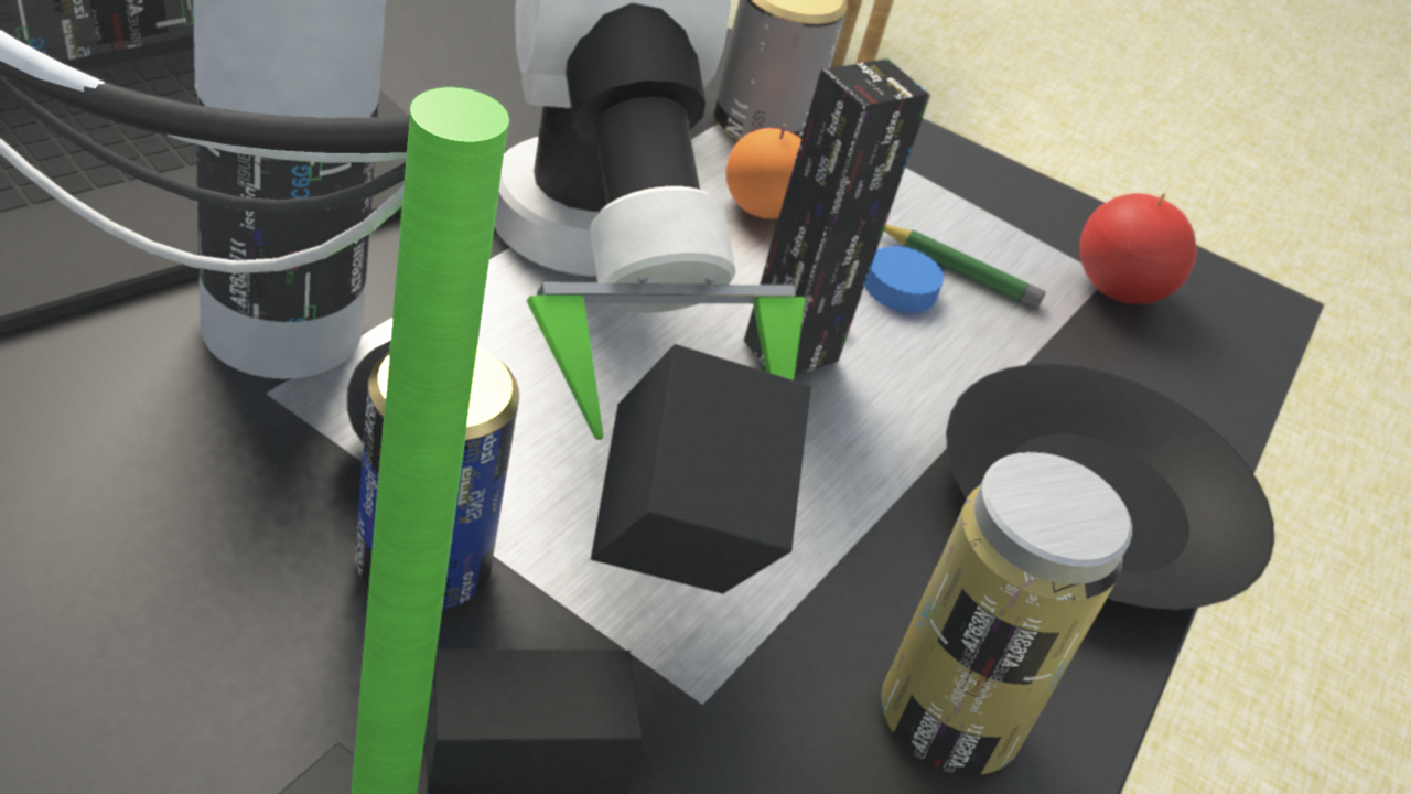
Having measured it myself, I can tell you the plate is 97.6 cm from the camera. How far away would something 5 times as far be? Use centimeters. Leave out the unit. 488
